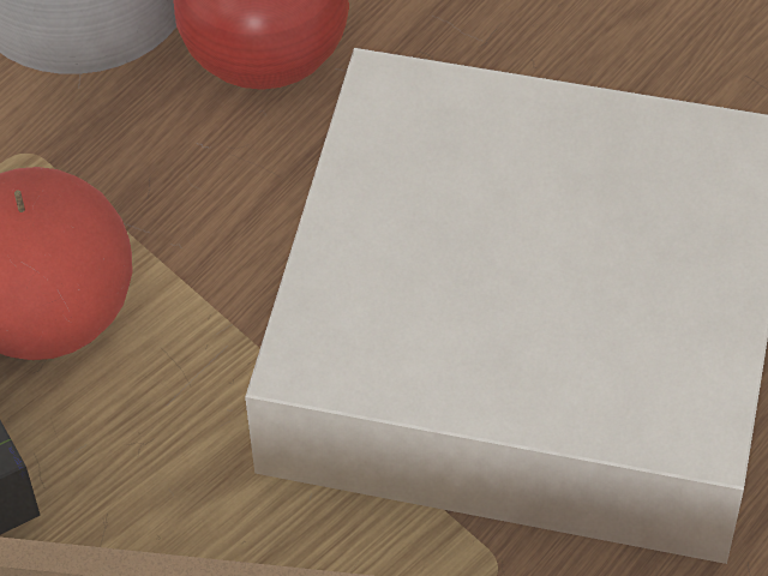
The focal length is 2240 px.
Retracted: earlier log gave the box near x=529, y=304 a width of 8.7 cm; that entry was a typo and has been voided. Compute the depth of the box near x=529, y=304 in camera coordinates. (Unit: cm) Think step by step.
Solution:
Physical size ≈ 17.7 cm
Opposite edges: (291, 251), (766, 342)
Size in the image = √((766 − 291)² + (342 − 251)²) = 484 px
Depth = focal length × physical size ÷ size in the image = 2240 × 17.7 ÷ 484 = 81.9 cm
